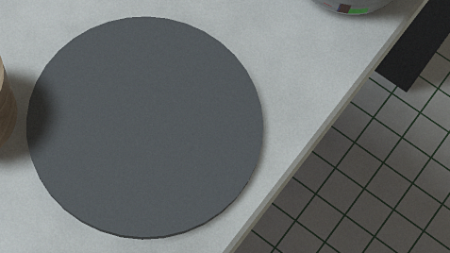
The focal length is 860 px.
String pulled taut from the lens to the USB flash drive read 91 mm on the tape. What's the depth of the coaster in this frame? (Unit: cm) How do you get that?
True span ≈ 9.9 cm
Endpoints: (26, 127), (262, 127)
Span in pixels = 262 - 26 = 236 px
Distance from the camera = focal length · true span / span in pixels = 860 · 9.9 / 236 = 36.1 cm
